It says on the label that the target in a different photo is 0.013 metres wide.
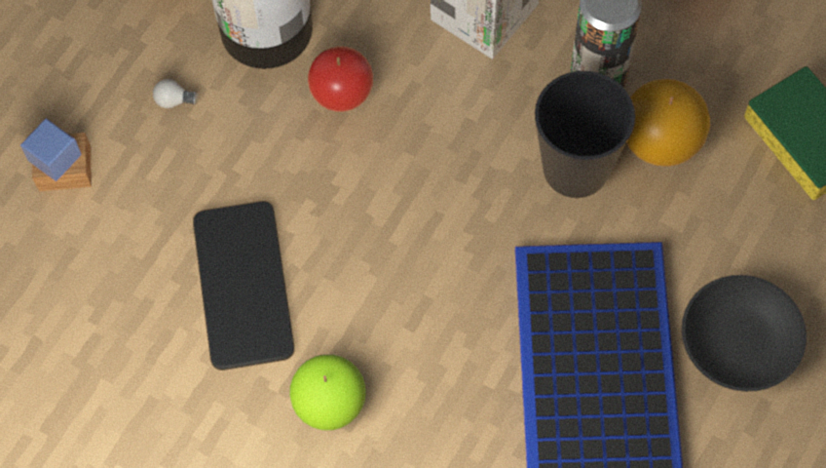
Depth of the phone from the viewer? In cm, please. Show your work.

Physical span ~ 7.3 cm
Endpoints: (202, 291), (284, 279)
Span in the image = sqrt((284 - 202)**2 + (291 - 279)**2) = 83 px
Focal length ~ 1730 px
Depth = focal length * physical span / span in the image = 1730 * 7.3 / 83 = 152.2 cm
